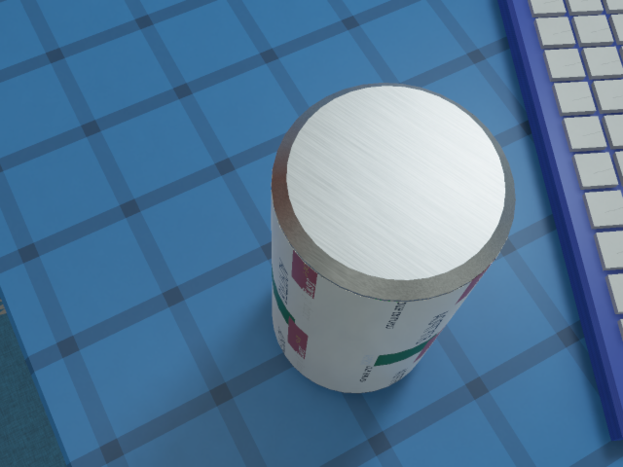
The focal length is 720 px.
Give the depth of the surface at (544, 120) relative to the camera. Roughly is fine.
33 cm
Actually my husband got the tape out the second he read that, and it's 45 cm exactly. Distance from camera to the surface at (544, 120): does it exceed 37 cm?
yes
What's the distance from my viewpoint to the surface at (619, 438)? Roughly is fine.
38 cm
